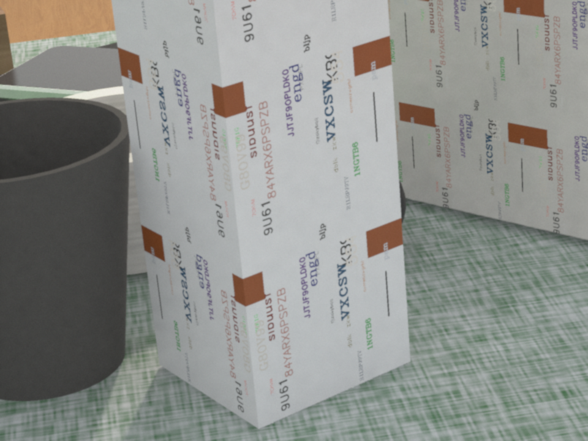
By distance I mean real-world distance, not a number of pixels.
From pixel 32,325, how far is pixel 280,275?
I'd say 0.092 metres.

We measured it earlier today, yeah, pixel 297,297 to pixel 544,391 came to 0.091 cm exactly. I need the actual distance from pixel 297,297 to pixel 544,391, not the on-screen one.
About 0.091 metres, going by the photo. Is 0.091 cm a typo?

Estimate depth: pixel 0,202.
Depth: 0.541 metres.

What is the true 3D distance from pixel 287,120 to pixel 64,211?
~0.084 metres

